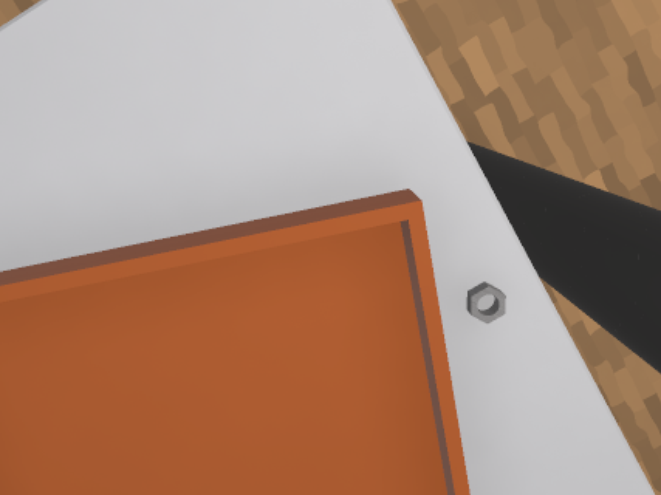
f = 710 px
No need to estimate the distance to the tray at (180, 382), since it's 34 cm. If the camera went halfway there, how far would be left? 17 cm
